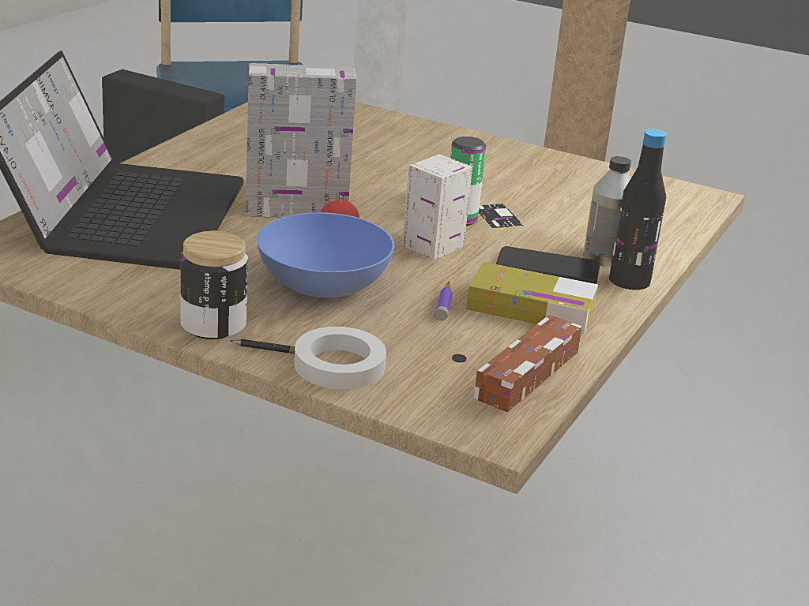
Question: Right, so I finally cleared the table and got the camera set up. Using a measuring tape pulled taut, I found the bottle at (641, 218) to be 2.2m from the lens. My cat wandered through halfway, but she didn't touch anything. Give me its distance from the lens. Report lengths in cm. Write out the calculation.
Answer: Distance = 220.0 cm (given)
So the depth is 220.0 cm.
